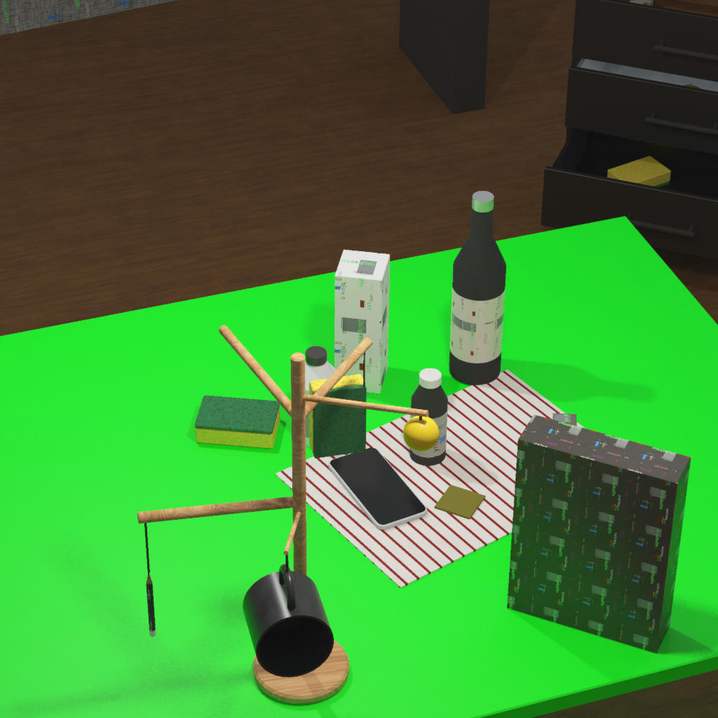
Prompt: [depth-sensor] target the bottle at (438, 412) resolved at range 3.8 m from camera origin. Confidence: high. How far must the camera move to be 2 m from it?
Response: That would be 1.8 m.

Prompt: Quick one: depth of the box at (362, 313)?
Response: The depth is 3.94 m.

